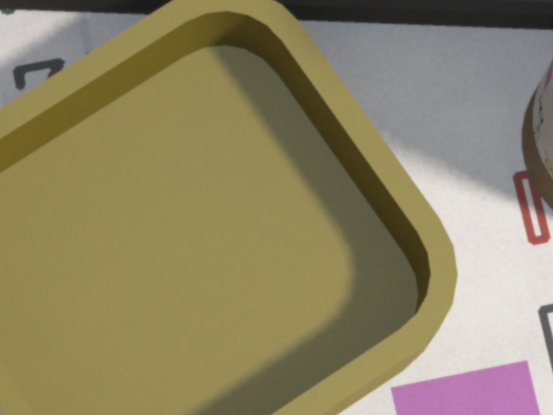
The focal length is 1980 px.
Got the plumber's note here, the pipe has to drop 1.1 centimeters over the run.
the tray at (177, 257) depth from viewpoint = 41.6 centimeters.
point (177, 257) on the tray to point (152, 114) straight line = 3.2 centimeters.
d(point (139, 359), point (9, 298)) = 3 centimeters.
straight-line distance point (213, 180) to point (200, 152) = 0.7 centimeters.
